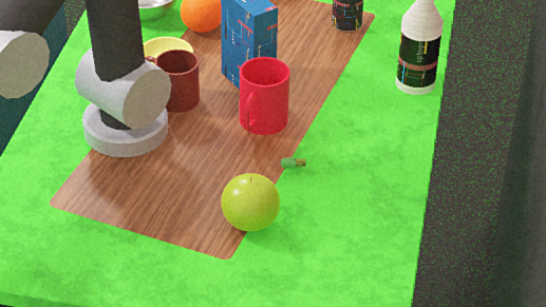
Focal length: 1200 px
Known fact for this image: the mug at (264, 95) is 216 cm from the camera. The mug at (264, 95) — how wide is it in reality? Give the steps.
Depth = 216.0 cm (as stated)
Endpoints: (240, 96), (288, 96)
Span in the image = 288 - 240 = 48 px
Real span = depth * span in the image / focal length = 216.0 * 48 / 1200 = 8.6 cm
